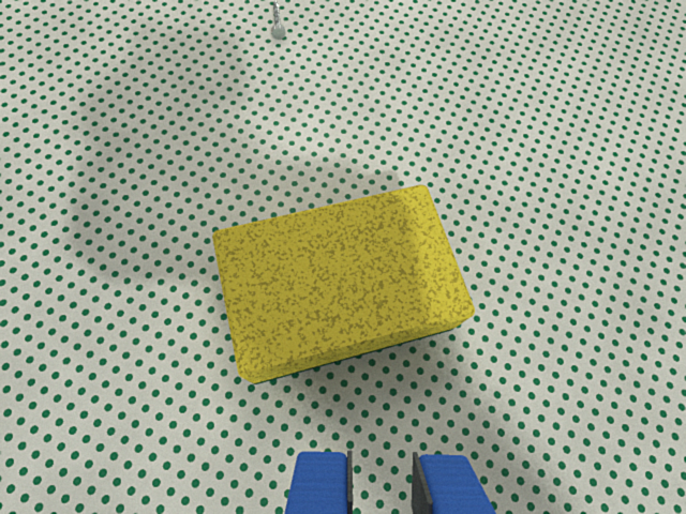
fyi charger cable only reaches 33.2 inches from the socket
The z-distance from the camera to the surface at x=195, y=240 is 9.7 inches.
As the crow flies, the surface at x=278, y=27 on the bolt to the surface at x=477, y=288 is 8.5 inches.
